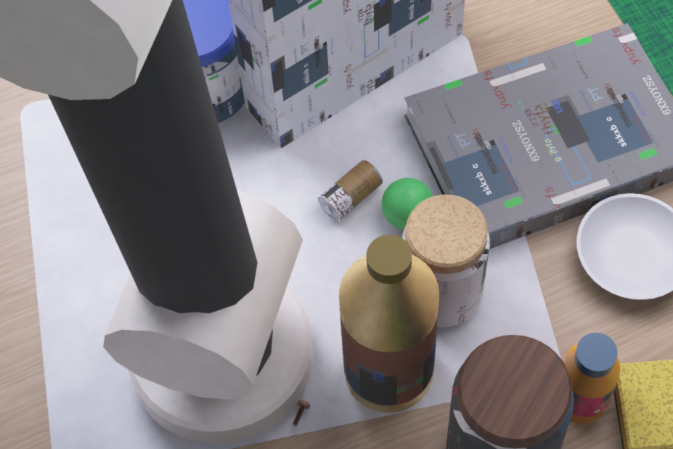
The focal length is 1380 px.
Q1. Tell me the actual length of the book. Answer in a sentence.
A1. The longest visible dimension of the book is 216 mm.

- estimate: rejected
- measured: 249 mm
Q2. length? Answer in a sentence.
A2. The true length of the book, not its pixel size, is 249 mm.

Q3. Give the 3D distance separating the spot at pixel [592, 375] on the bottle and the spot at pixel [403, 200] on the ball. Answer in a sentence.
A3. The straight-line distance between the spot at pixel [592, 375] on the bottle and the spot at pixel [403, 200] on the ball is 252 mm.

